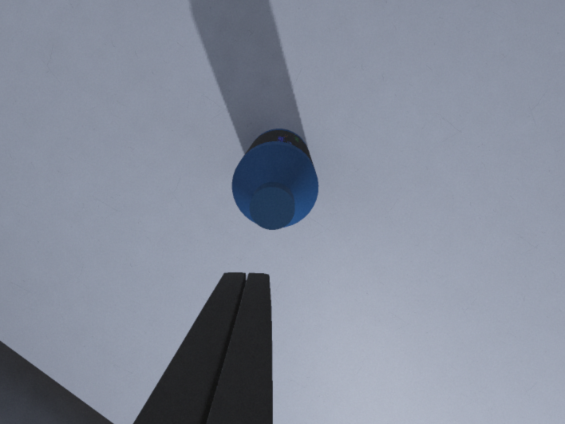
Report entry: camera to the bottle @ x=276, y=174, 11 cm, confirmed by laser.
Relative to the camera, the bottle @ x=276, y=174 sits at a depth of 11 cm.
